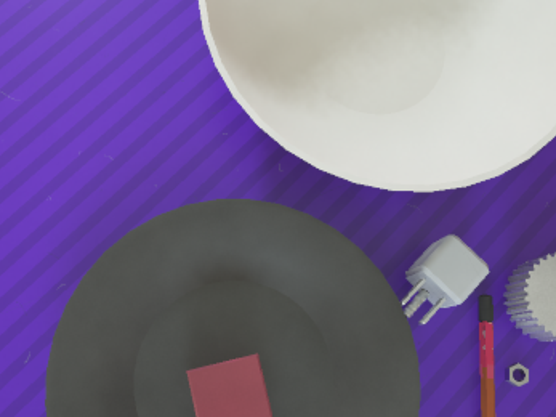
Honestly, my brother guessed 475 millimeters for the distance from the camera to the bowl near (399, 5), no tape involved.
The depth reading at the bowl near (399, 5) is 385 millimeters.
